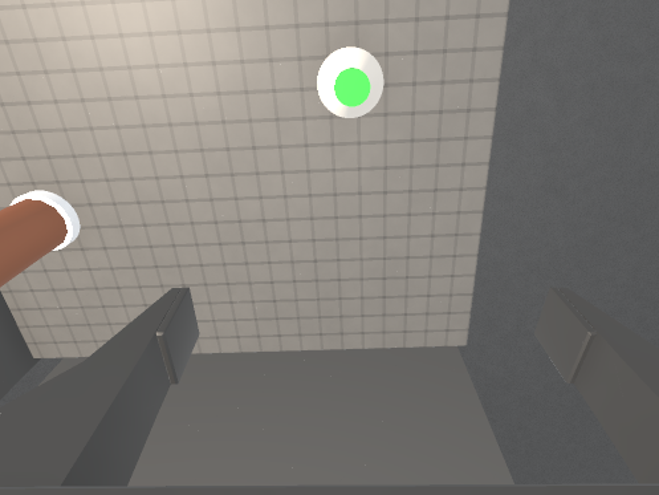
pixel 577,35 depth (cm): 120
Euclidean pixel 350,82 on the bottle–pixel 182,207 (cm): 35.1
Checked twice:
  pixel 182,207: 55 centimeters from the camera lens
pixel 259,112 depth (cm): 48.6
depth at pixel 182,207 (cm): 55
